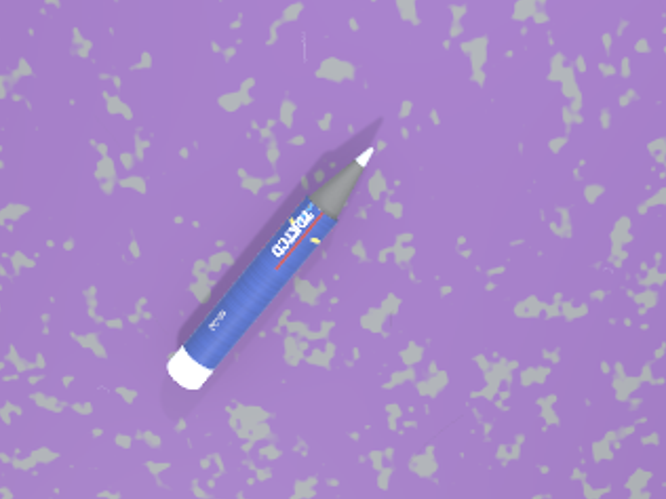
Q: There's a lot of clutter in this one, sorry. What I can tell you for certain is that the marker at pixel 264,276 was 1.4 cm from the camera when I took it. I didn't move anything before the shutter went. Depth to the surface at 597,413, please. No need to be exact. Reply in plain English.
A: Roughly 32 cm.
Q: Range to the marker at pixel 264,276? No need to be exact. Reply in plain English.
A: I think there's been a mix-up: it looks like 30 cm, not 1.4 cm.
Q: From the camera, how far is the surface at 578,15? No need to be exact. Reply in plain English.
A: About 29 cm.
